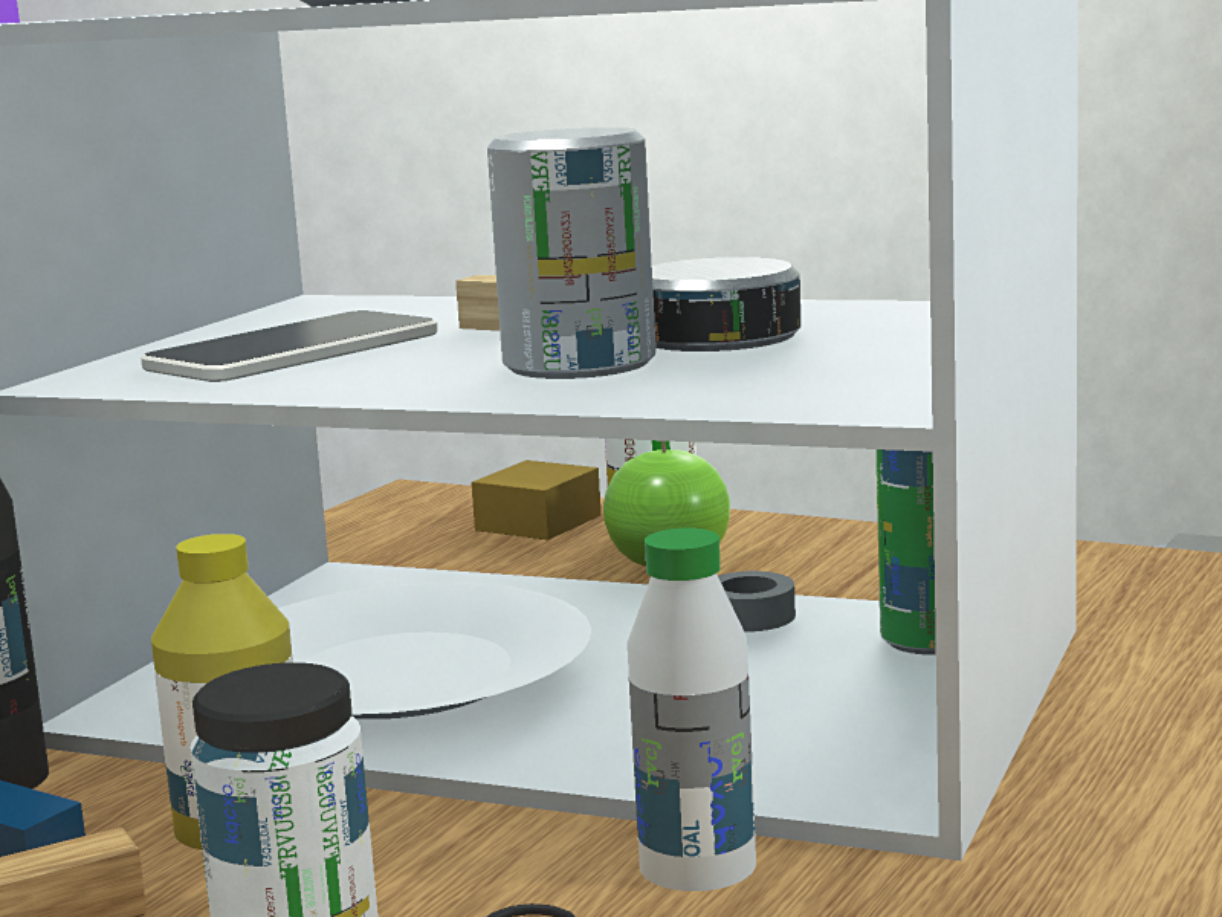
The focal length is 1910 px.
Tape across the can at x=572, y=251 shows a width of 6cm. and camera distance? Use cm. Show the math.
Actual size = 6.0 cm (given)
Edges: (496, 257), (650, 249)
Size in the image = sqrt((650 - 496)^2 + (257 - 249)^2) = 154 px
Depth = focal length * actual size / size in the image = 1910 * 6.0 / 154 = 74.4 cm
